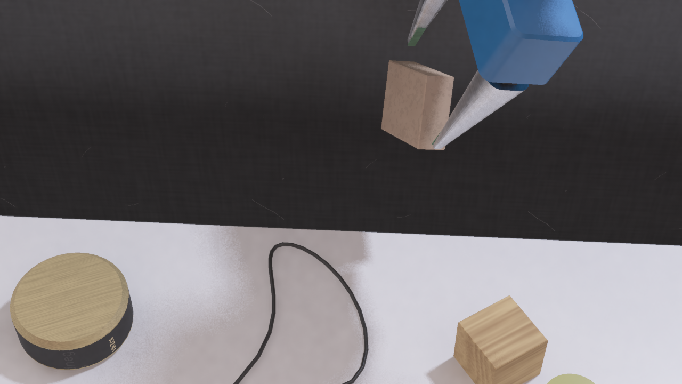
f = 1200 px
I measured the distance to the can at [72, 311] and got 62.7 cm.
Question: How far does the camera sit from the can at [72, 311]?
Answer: 62.7 cm

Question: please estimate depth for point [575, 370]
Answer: 63.4 cm

